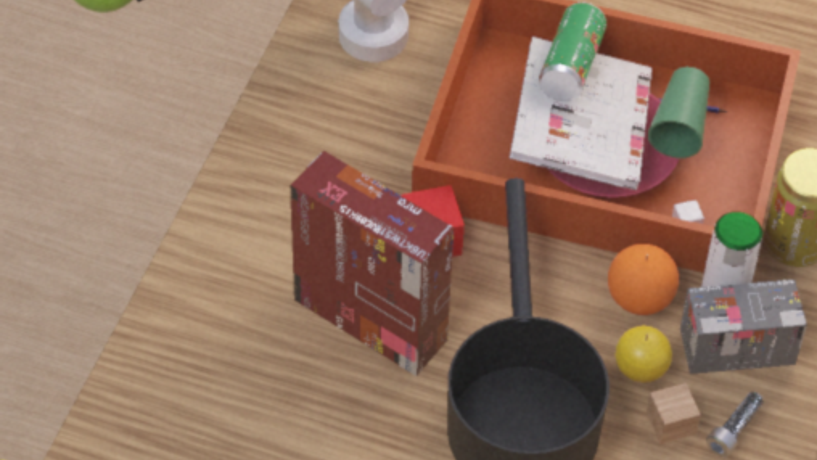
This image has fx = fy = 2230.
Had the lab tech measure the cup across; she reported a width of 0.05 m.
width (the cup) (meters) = 0.05
